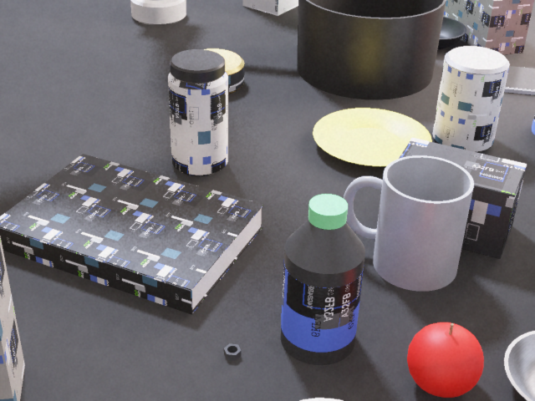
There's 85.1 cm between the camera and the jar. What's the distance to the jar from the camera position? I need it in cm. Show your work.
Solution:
Depth ~ 85.1 cm, as given
No estimate is needed, so the answer is 85.1 cm.
